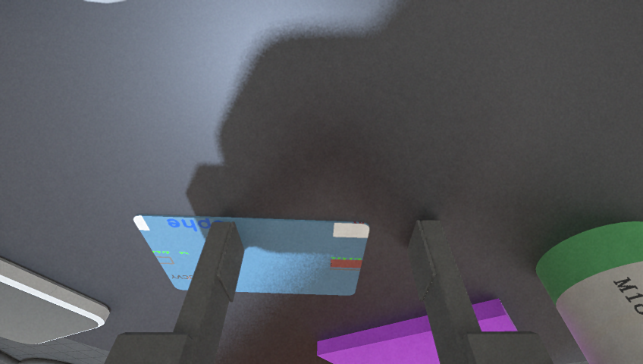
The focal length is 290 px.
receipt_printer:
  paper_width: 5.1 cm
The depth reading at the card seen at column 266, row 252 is 11.7 cm.
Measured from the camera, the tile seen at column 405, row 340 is 15.9 cm away.
